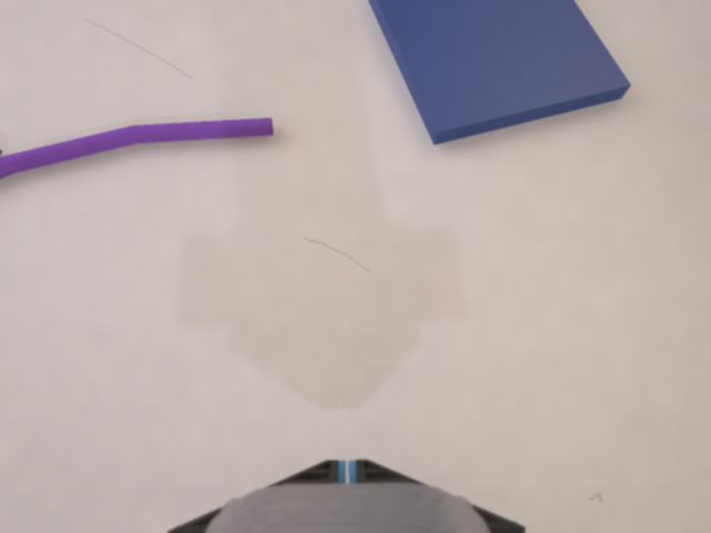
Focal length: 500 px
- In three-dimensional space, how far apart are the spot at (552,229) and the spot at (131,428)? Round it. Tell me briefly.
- About 0.15 m.
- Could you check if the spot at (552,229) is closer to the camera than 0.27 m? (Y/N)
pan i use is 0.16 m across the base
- Y
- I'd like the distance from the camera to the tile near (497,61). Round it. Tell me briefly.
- 0.2 m, roughly.
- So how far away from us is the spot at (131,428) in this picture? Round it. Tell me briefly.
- About 0.15 m.
